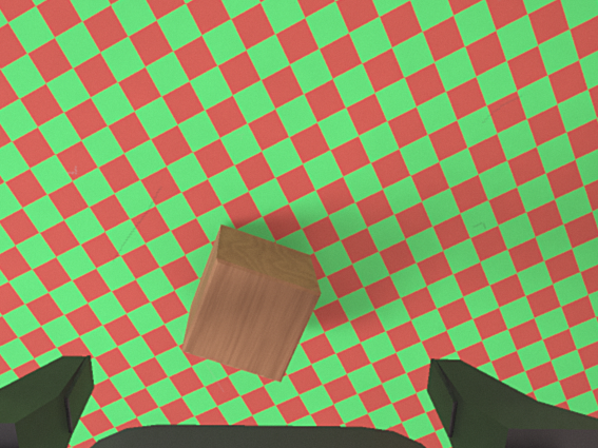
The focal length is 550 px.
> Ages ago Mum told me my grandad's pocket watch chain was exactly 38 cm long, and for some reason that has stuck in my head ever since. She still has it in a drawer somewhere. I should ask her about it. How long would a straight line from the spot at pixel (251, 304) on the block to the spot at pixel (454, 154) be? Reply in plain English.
Between the spot at pixel (251, 304) on the block and the spot at pixel (454, 154), the distance is 8.8 cm.
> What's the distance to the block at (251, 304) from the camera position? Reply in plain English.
The camera sees the block at (251, 304) at a depth of 17.1 cm.
